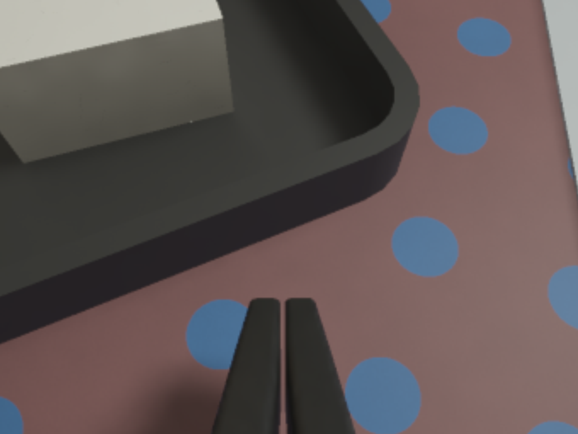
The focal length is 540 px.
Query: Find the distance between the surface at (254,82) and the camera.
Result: 193 millimeters
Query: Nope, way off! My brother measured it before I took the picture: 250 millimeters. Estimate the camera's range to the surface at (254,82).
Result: 250 millimeters
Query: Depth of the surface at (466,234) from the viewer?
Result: 219 millimeters
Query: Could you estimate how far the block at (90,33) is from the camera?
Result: 192 millimeters
